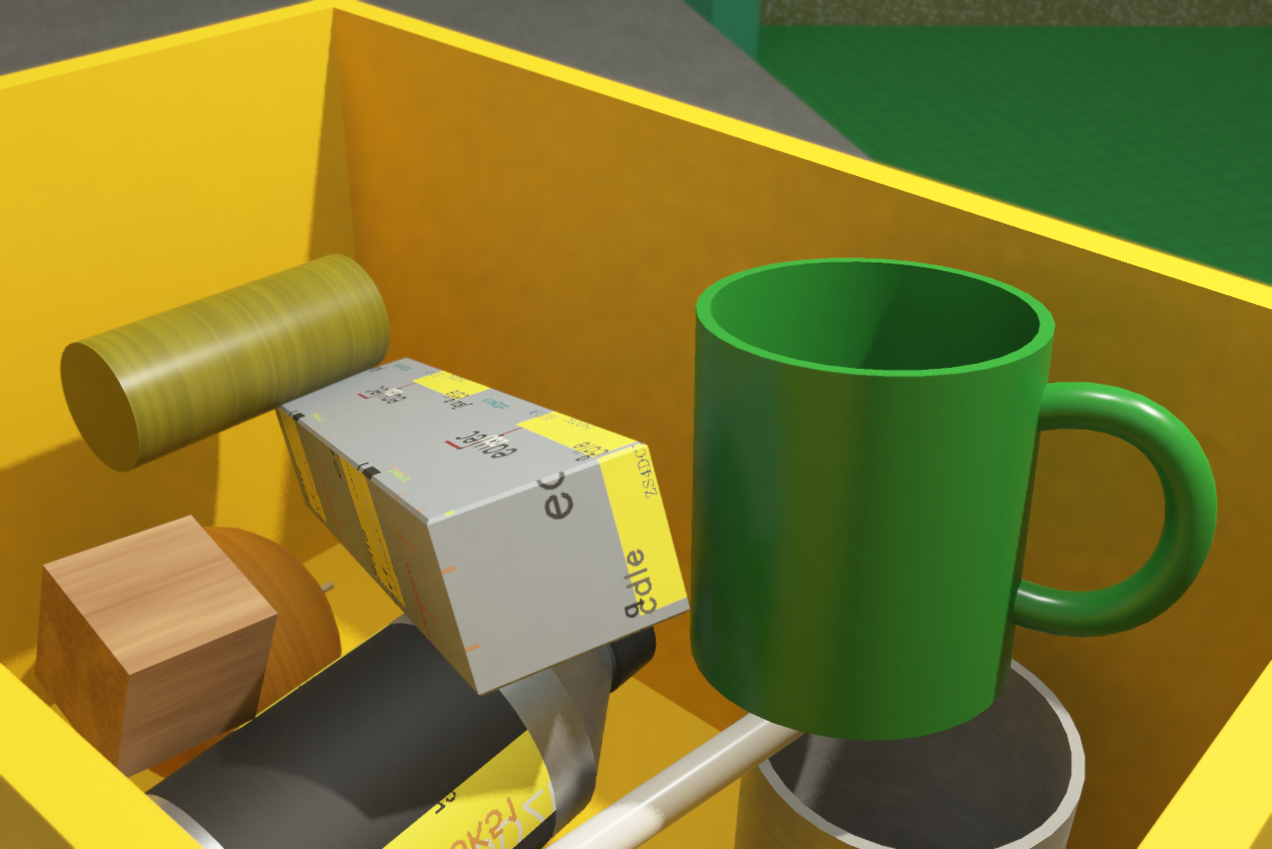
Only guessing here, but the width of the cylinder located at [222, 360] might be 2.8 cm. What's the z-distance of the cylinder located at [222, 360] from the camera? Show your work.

Real size: about 3.8 cm
Opposite edges: (205, 297), (248, 420)
Size in pixels = sqrt((248 - 205)^2 + (420 - 297)^2) = 130 px
Focal length: about 1390 px
Distance = focal length * real size / size in pixels = 1390 * 3.8 / 130 = 40.6 cm
